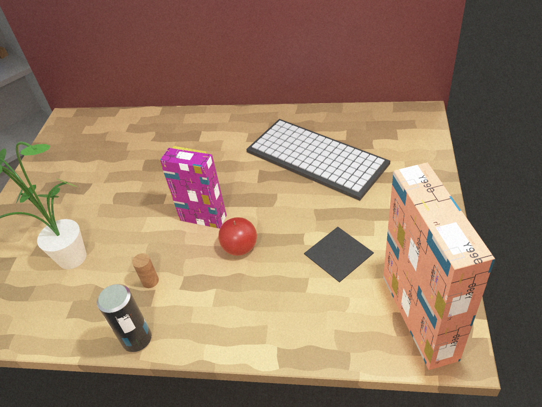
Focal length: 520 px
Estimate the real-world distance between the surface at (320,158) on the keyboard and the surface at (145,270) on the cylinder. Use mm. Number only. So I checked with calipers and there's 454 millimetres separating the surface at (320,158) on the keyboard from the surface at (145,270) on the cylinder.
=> 454
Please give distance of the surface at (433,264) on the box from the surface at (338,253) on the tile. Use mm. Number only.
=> 312
